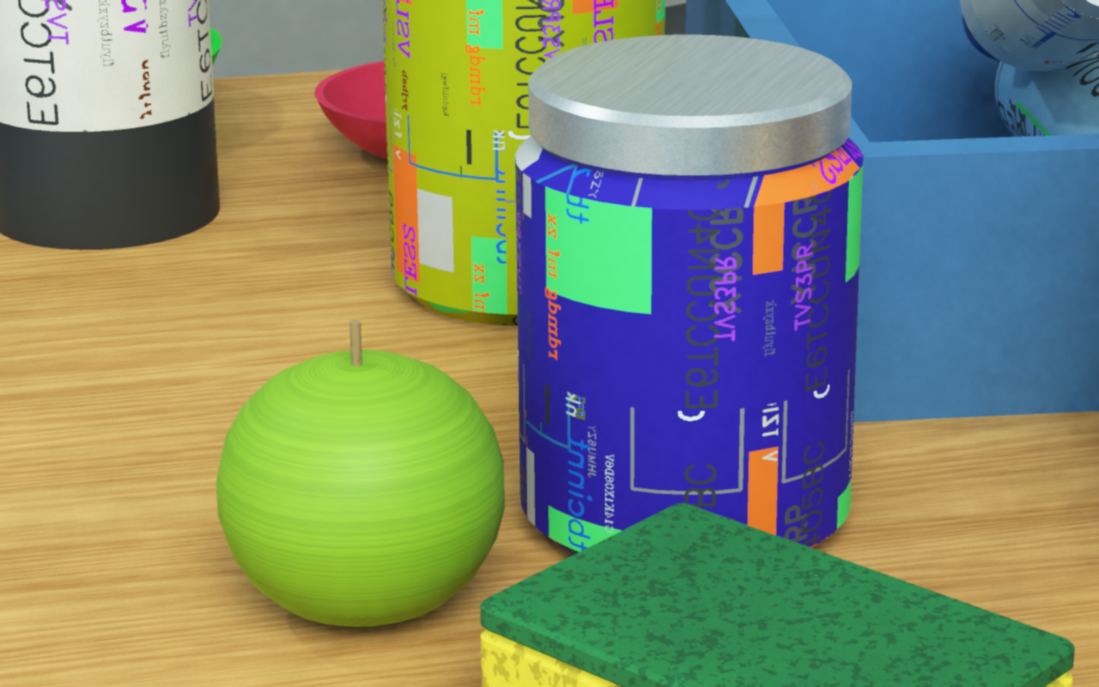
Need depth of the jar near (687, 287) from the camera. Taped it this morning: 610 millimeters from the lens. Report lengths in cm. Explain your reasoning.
Depth: about 61.0 cm (your figure)
There's nothing to calculate: the depth is 61.0 cm.
